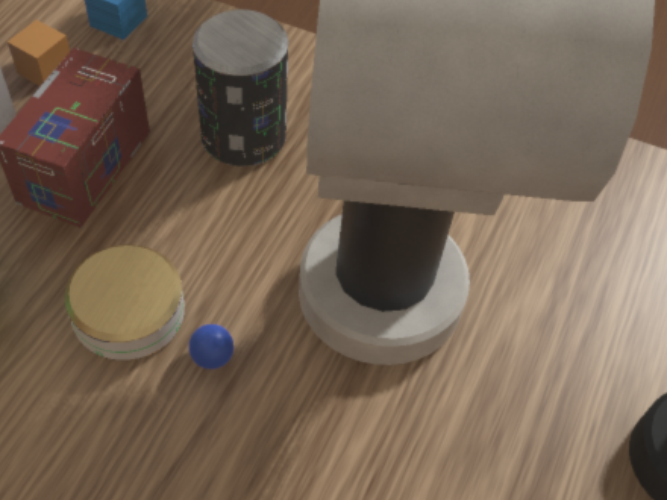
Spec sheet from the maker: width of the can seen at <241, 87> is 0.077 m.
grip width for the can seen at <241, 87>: 0.077 m.
